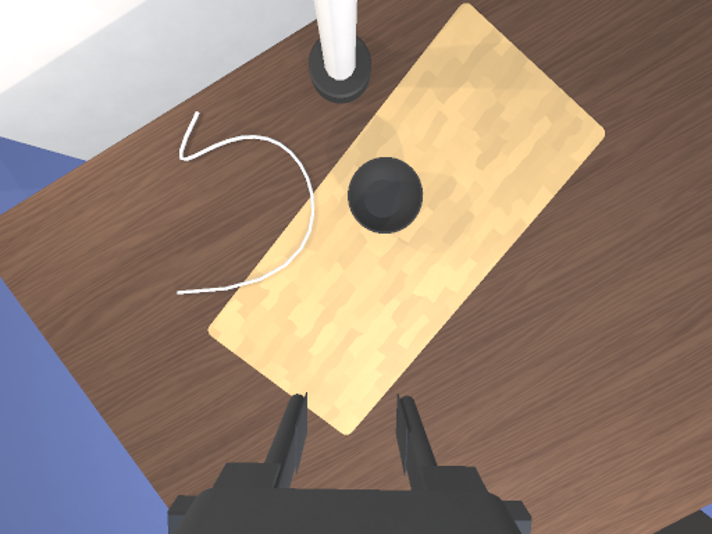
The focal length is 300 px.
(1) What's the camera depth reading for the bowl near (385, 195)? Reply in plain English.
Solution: The depth is 0.457 m.
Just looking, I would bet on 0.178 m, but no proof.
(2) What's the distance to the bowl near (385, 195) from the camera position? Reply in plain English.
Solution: Looks like 0.457 m.
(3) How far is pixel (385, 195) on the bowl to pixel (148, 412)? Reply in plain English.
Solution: Looks like 0.526 m.
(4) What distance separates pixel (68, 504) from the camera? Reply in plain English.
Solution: Maybe 1.242 m.
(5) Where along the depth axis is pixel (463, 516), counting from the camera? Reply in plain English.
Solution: It's 0.07 m away.
